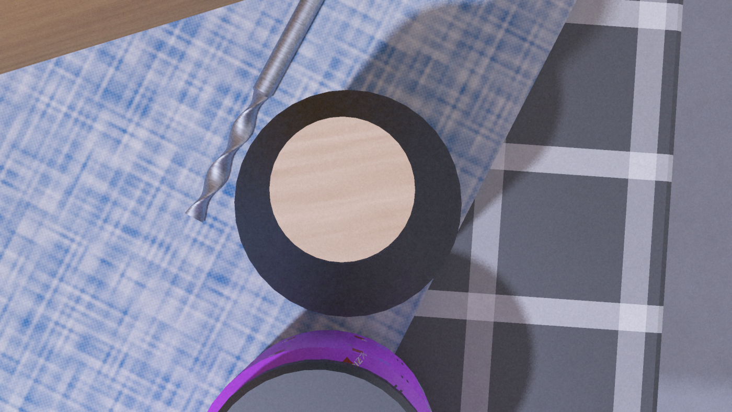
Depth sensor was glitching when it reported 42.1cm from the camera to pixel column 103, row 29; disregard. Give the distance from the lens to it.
53.8cm.
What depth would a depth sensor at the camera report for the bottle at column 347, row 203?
33.1cm.
